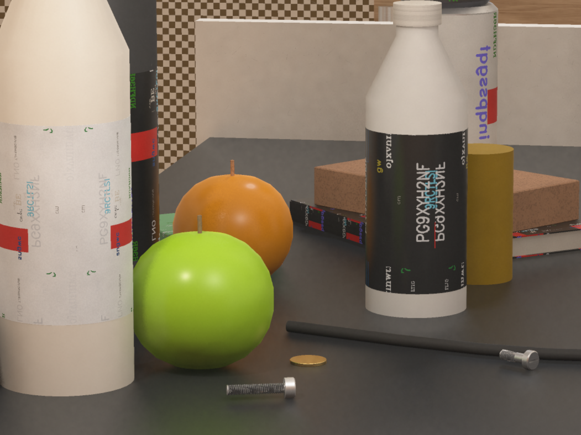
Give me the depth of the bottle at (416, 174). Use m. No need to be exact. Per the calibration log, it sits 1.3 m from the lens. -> 1.3 m
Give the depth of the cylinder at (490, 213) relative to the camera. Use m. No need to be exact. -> About 1.4 m
